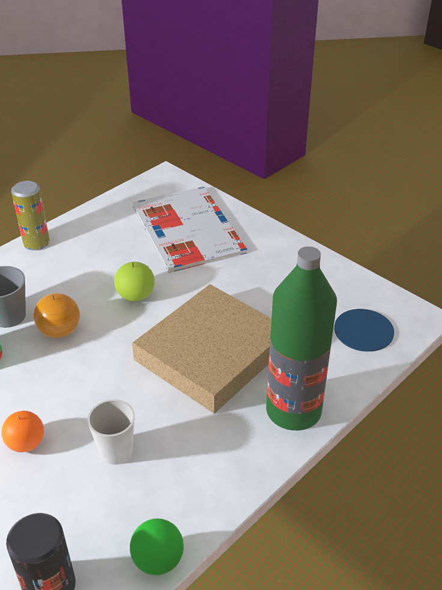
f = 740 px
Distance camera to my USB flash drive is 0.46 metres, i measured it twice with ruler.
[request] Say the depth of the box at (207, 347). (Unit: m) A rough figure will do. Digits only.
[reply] 1.21
